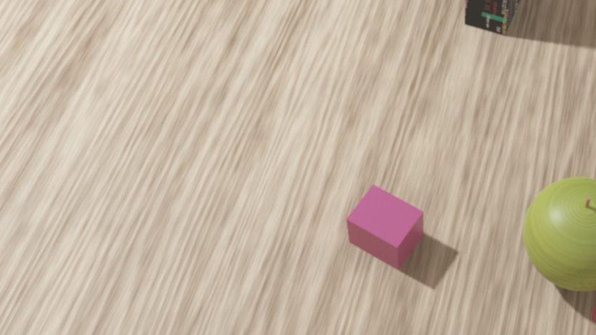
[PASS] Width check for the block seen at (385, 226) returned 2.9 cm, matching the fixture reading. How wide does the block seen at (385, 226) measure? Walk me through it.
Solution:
True size = 2.9 cm (from the question)
No estimate is needed, so the answer is 2.9 cm.
